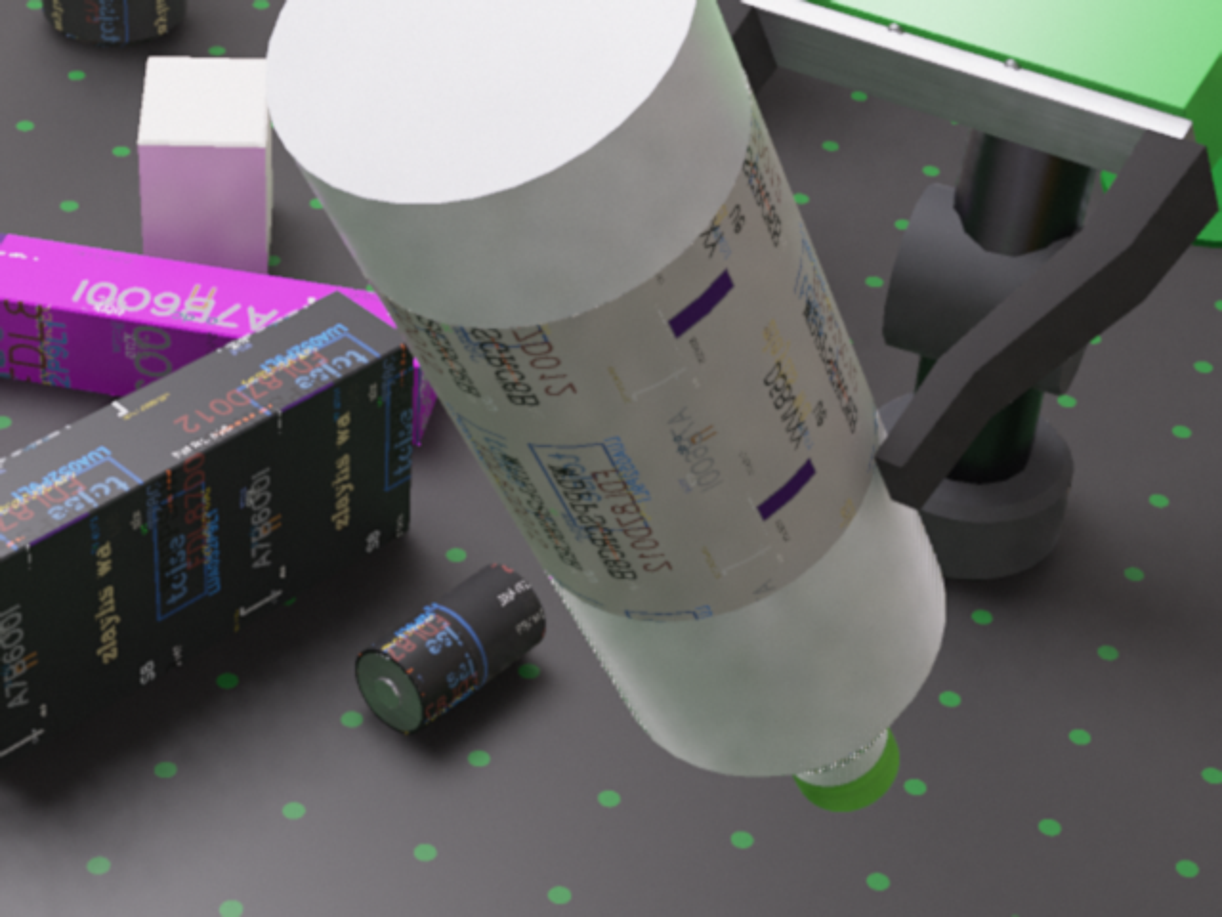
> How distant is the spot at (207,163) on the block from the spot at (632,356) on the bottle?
Around 57.3cm.
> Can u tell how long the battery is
Around 6.8cm.
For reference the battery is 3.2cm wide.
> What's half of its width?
1.6cm.
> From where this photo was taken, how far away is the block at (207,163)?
Around 109.9cm.
